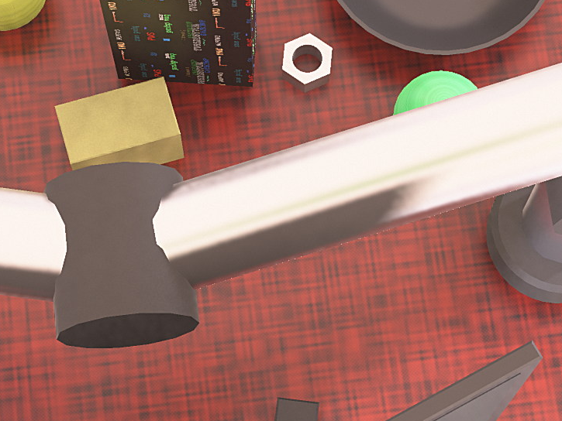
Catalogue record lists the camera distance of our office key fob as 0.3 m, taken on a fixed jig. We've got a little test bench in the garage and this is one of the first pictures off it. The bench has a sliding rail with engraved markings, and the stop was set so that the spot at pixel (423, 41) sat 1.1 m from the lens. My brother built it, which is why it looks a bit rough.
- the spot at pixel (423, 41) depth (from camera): 1.1 m.
